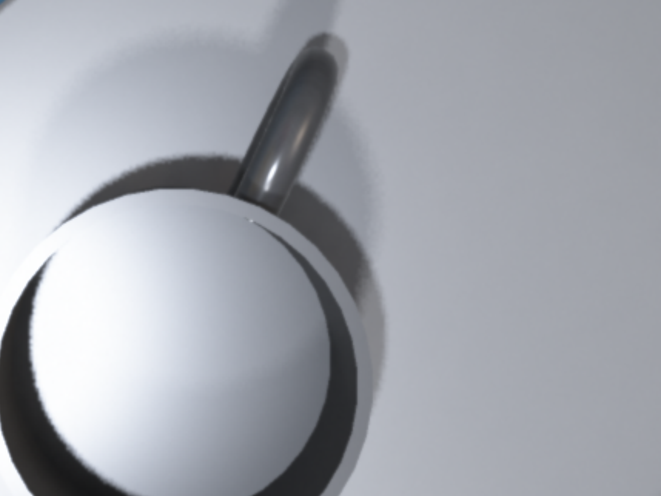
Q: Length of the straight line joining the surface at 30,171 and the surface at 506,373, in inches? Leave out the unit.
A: 4.7
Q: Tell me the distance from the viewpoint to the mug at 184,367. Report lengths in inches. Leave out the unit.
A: 23
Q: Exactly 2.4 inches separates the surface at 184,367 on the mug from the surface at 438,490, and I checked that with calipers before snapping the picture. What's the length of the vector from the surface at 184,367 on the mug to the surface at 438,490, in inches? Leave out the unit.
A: 2.4
